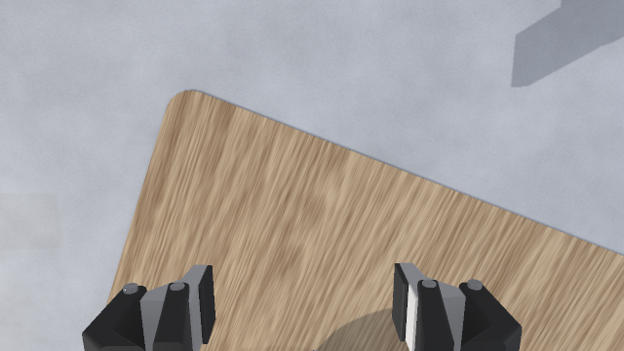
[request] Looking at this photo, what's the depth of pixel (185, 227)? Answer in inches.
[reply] About 9.5 inches from the camera.
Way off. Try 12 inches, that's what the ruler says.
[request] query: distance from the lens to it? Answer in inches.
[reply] The camera is 12 inches from pixel (185, 227).
